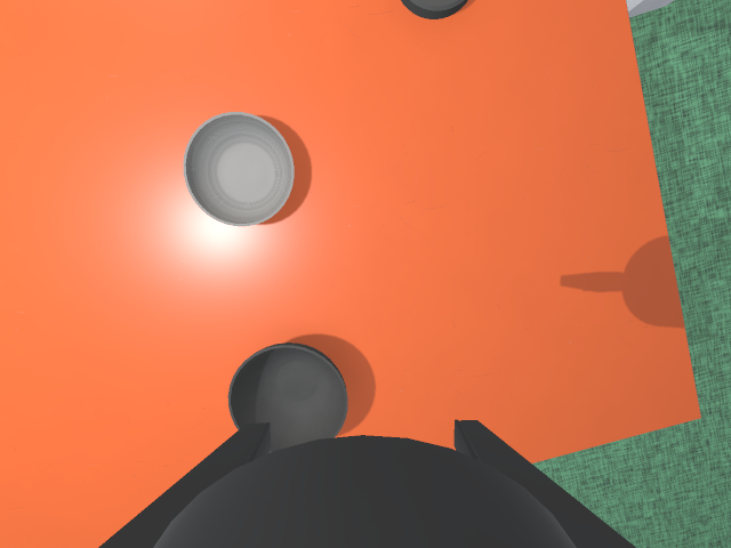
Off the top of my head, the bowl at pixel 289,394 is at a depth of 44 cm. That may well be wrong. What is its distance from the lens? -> 46.6 cm
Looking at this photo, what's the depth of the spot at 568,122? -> 41.6 cm
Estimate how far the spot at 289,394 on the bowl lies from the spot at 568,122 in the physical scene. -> 46.4 cm
